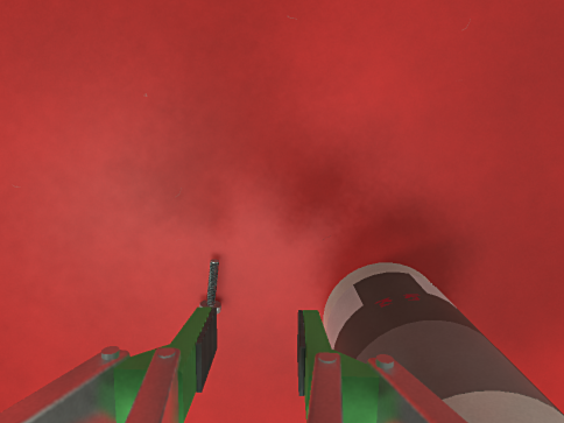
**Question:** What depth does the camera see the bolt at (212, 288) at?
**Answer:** around 0.216 m

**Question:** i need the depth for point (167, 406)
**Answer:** around 0.088 m

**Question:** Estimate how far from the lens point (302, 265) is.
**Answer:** around 0.223 m

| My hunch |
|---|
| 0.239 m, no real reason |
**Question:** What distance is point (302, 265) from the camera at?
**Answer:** around 0.223 m

